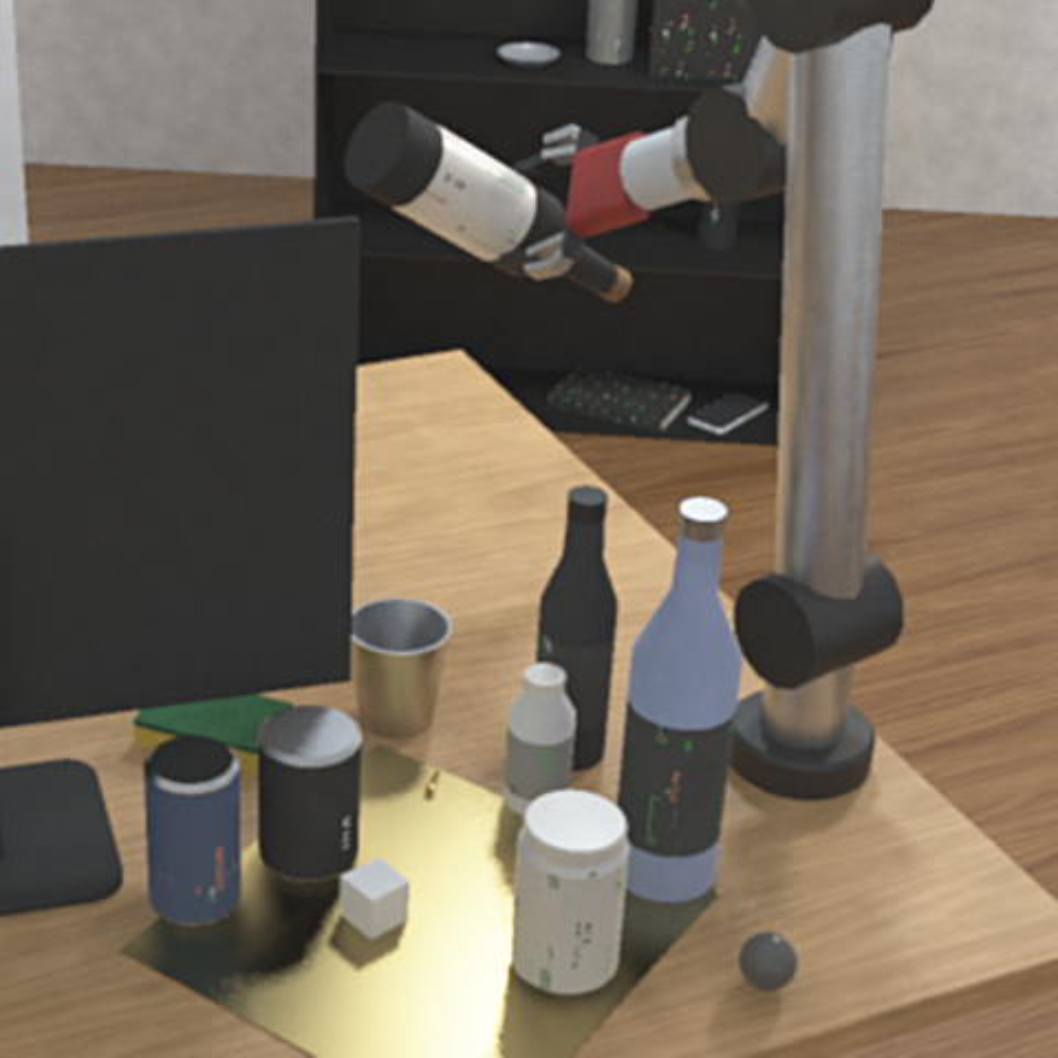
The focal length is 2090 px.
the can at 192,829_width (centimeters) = 6
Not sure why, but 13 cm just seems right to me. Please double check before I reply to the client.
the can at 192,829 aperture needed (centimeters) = 6
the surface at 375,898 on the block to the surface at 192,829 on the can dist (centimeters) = 14
